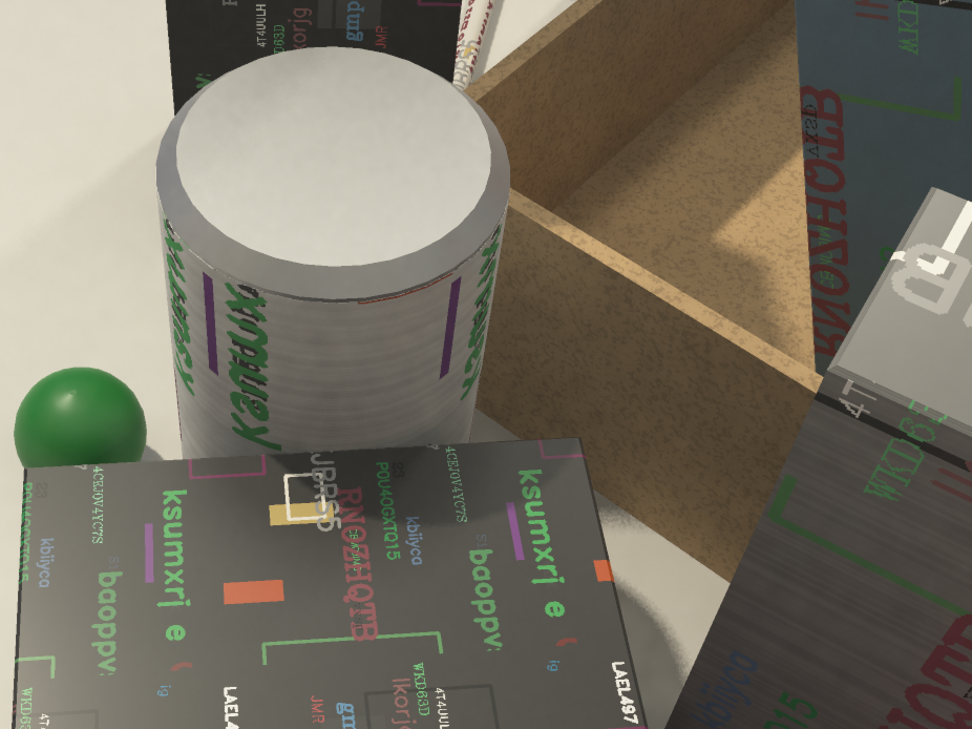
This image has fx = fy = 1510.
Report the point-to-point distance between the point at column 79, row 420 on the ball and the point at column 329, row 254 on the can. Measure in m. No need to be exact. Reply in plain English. 0.11 meters or so.
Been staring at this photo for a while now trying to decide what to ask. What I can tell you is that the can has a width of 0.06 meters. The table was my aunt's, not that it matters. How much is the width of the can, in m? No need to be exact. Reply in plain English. 0.06 meters
